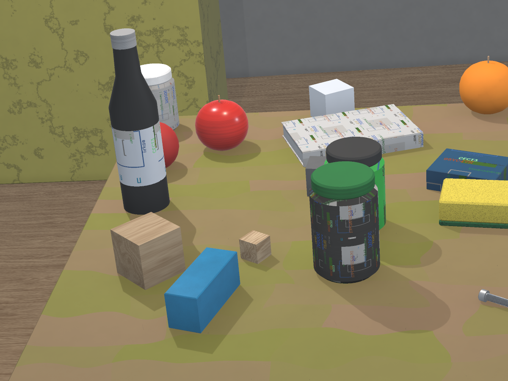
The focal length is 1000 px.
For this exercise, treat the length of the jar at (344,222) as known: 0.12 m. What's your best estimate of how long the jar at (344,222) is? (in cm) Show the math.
Actual size = 12.0 cm (your figure)
There's nothing to calculate: the length is 12.0 cm.
